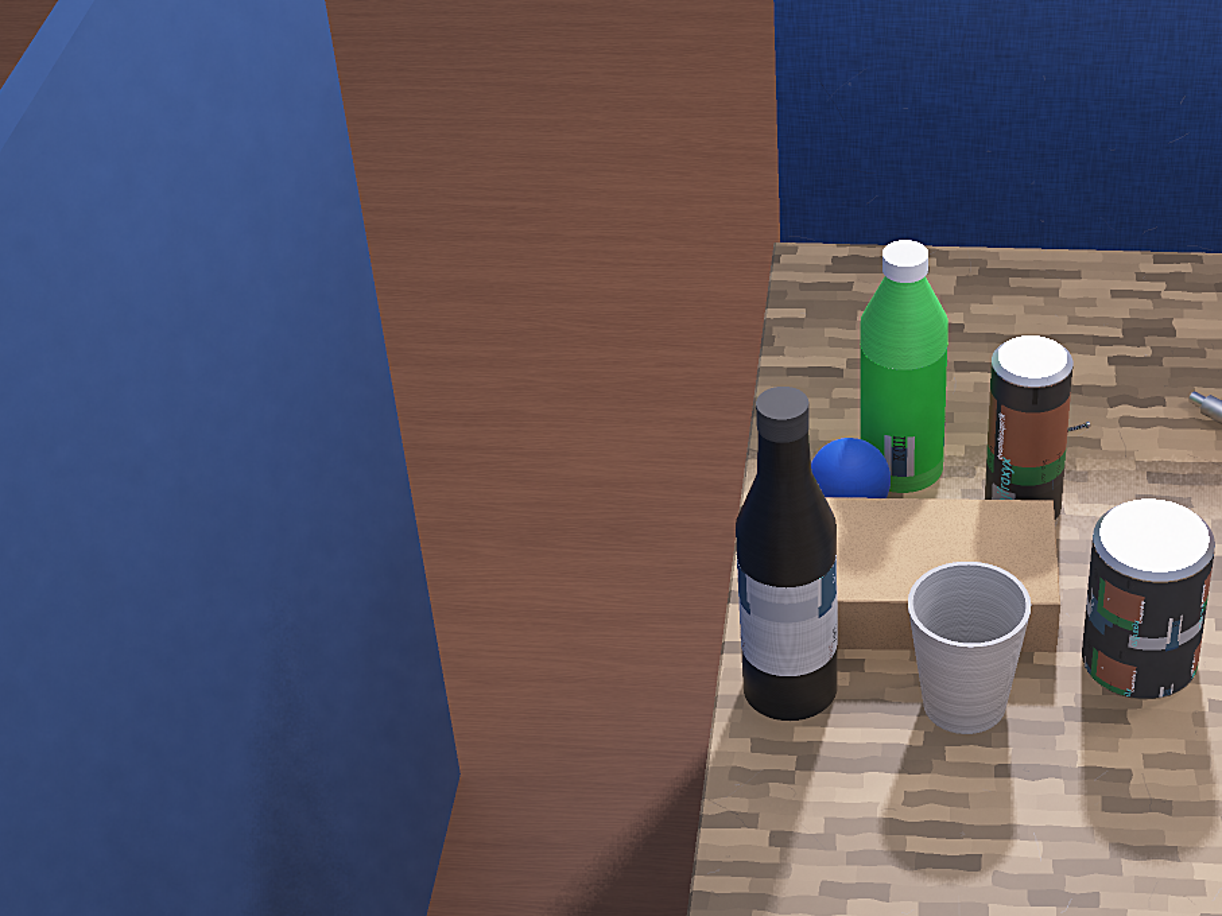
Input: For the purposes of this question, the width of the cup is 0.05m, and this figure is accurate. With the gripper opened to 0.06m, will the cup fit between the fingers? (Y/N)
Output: Y
